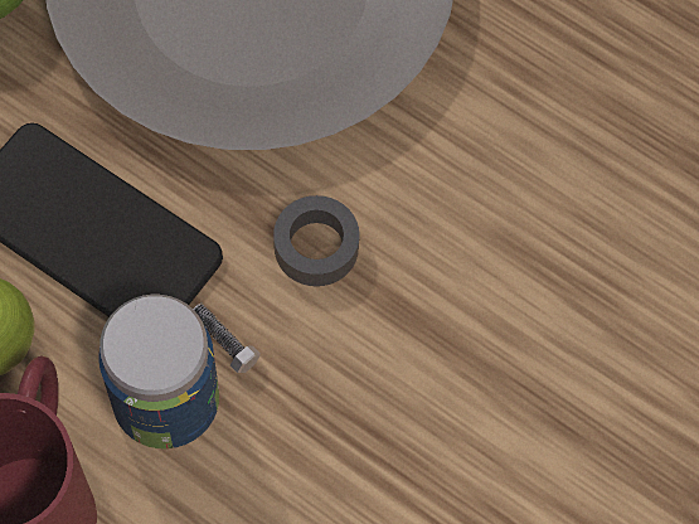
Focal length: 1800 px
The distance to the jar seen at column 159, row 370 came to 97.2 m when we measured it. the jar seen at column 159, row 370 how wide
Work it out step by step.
97.2 m can't be right, so I'll go by the picture.
Distance from the camera ≈ 97.2 cm
Edge pixels: (106, 388), (213, 354)
Size in the image = √((213 − 106)² + (388 − 354)²) = 112 px
True size = distance from the camera × size in the image / focal length = 97.2 × 112 / 1800 = 6.0 cm
